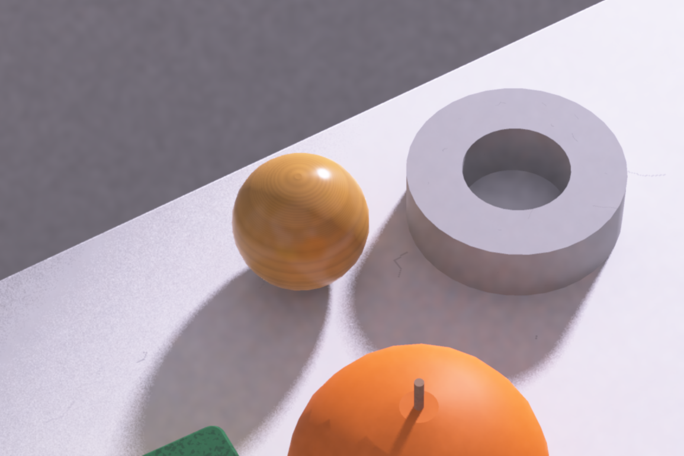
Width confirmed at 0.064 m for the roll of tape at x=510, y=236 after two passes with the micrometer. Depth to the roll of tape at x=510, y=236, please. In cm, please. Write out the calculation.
Actual size ≈ 6.4 cm (your figure)
Endpoints: (406, 191), (625, 191)
Apparent size = 625 - 406 = 219 px
Focal length ≈ 2190 px
Depth = focal length × actual size / apparent size = 2190 × 6.4 / 219 = 64.0 cm
